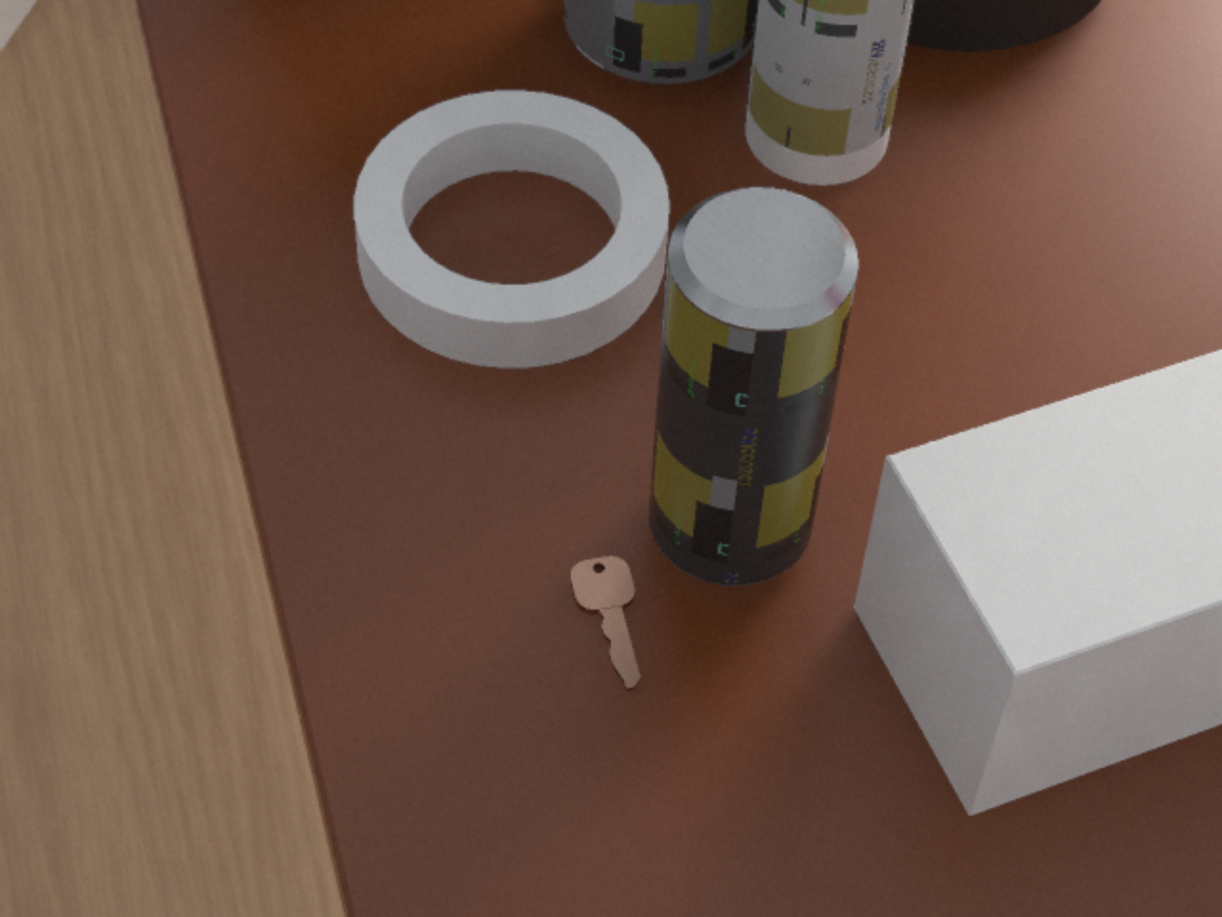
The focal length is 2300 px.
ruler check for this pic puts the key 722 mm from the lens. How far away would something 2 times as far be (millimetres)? 1444
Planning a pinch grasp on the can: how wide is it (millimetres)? 51
